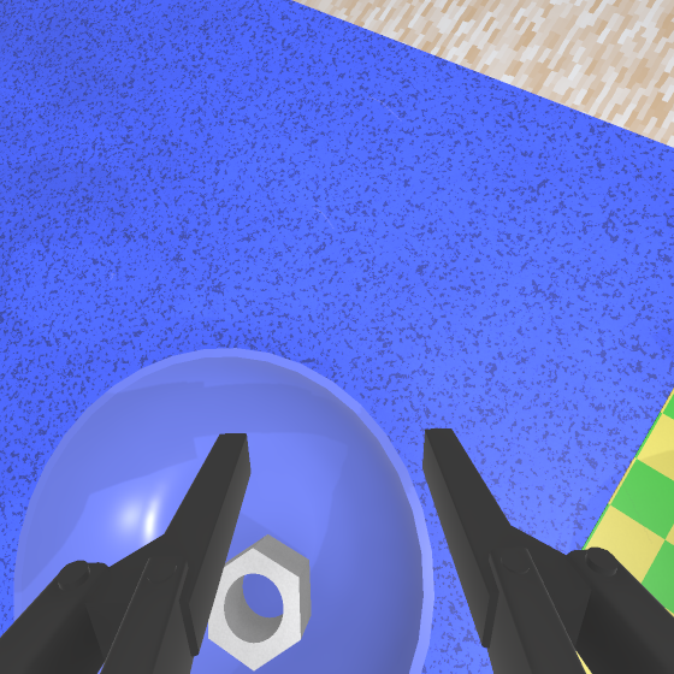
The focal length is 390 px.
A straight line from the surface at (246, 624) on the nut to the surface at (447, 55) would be 131.7 cm long.
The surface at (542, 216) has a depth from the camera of 16.8 cm.
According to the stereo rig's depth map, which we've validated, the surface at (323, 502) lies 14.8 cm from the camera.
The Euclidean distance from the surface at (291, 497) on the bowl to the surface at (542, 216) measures 15.1 cm.
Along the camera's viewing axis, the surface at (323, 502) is 14.8 cm out.
